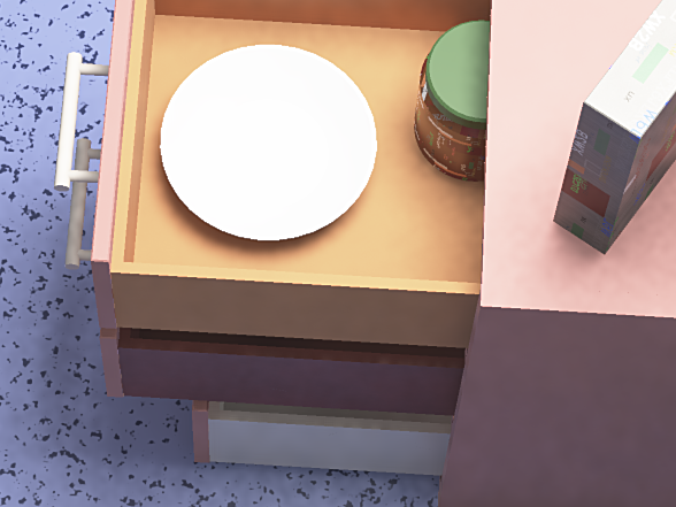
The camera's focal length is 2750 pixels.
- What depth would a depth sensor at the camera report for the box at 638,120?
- 165 cm
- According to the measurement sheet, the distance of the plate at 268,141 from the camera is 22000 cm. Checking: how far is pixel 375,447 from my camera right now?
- 213 cm
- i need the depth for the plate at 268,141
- 22000 cm can't be right. It looks like about 198 cm.
